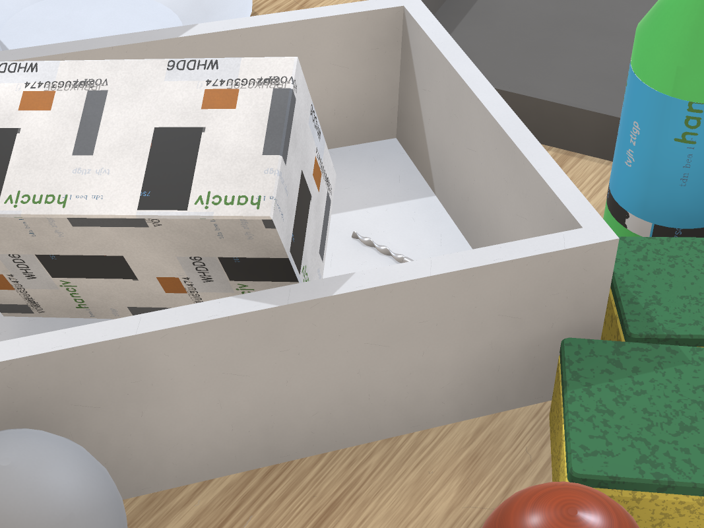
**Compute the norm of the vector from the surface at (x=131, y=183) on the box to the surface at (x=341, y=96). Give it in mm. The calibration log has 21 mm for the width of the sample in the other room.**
Close to 198 mm.

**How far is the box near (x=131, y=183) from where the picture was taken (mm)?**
472 mm, roughly.

